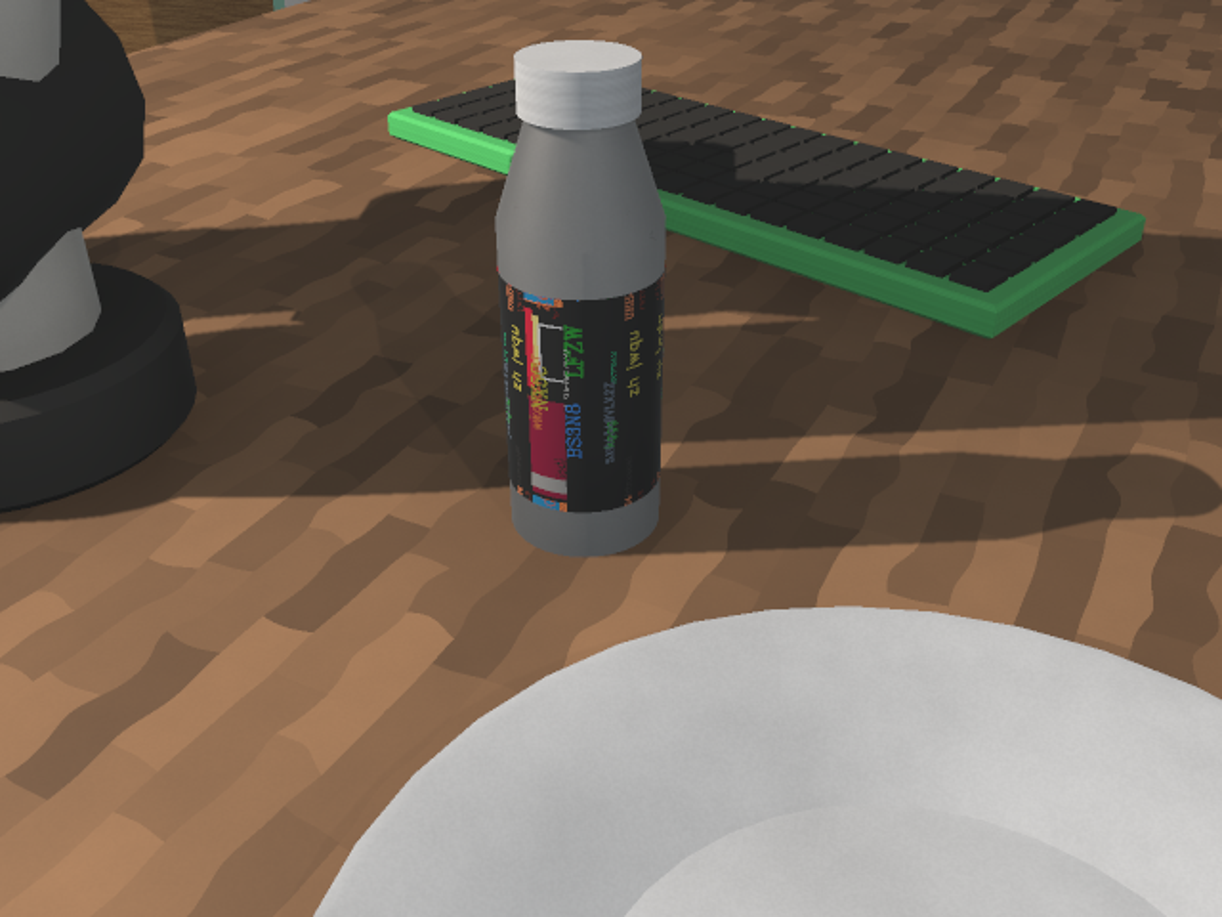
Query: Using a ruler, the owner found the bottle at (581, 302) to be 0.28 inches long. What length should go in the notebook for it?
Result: I think there's been a mix-up: it looks like 5.3 inches, not 0.28 inches.
